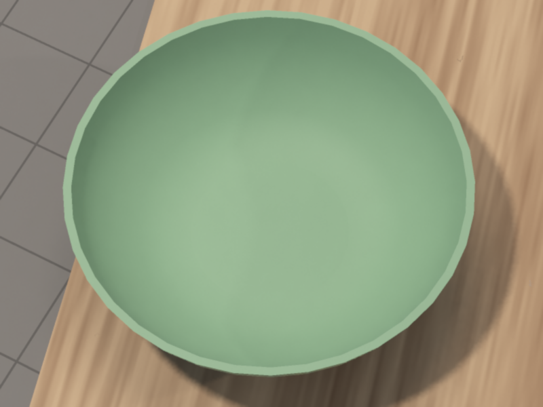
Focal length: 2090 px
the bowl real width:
6 in
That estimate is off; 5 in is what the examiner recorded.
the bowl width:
5 in
